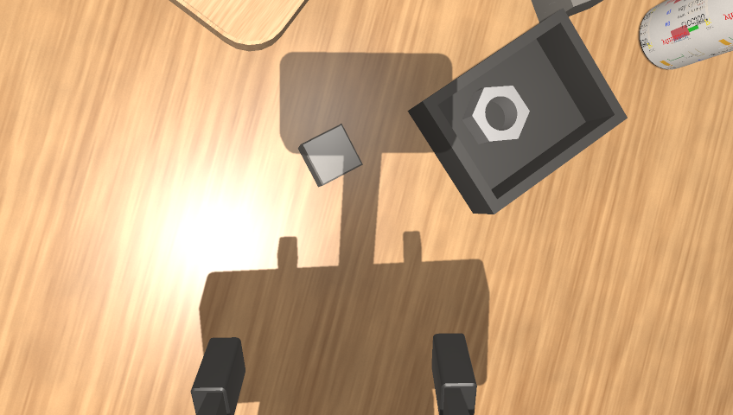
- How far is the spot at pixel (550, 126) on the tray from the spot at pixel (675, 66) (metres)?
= 0.112
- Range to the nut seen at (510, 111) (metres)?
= 0.404
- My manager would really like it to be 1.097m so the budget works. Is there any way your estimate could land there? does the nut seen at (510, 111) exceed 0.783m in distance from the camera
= No.
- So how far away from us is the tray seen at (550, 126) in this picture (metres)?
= 0.422
